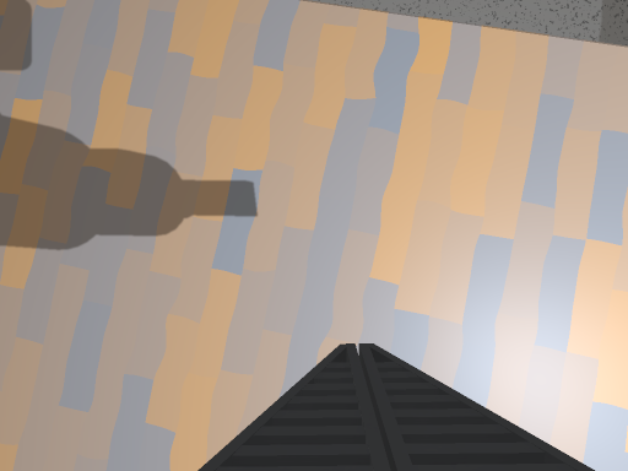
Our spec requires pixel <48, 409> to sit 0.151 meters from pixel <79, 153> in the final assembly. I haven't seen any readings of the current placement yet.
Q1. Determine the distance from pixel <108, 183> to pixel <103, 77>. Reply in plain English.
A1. From pixel <108, 183> to pixel <103, 77> it is 0.062 meters.

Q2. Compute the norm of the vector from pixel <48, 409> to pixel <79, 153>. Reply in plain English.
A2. Pixel <48, 409> and pixel <79, 153> are 0.144 meters apart.

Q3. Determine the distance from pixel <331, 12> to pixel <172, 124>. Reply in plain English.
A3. Pixel <331, 12> and pixel <172, 124> are 0.109 meters apart.

